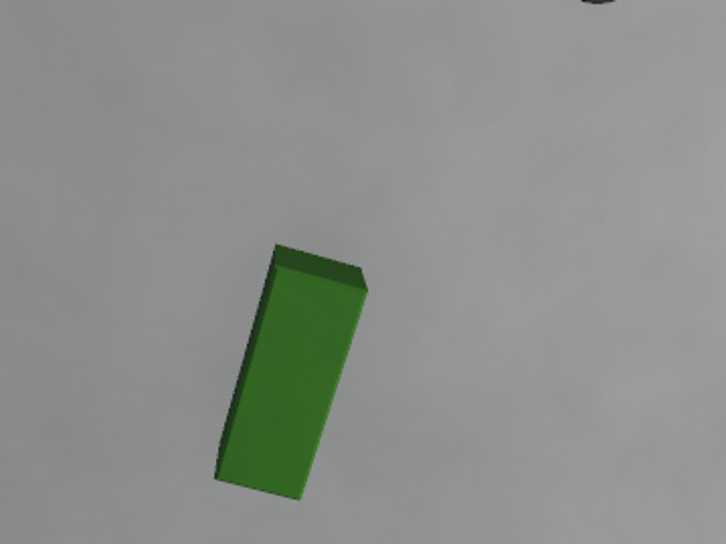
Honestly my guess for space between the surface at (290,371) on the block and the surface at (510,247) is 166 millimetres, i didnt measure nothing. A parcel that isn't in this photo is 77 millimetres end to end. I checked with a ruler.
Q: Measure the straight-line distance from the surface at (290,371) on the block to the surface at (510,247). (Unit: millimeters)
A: about 94 millimetres
